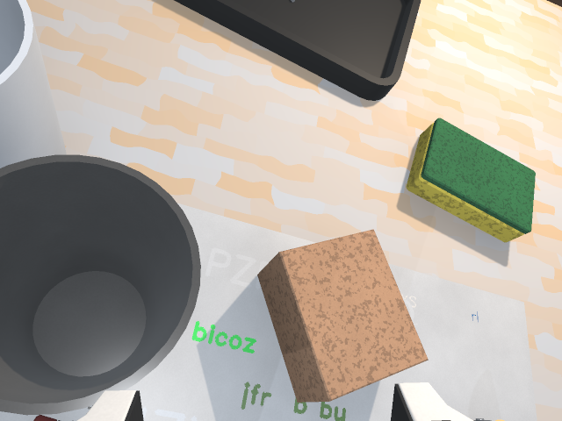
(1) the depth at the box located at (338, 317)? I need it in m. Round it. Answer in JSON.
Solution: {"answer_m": 0.23}
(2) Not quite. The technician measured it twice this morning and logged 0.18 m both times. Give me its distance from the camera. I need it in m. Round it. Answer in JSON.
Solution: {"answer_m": 0.18}
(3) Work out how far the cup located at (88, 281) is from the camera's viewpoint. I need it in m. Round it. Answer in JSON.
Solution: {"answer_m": 0.19}
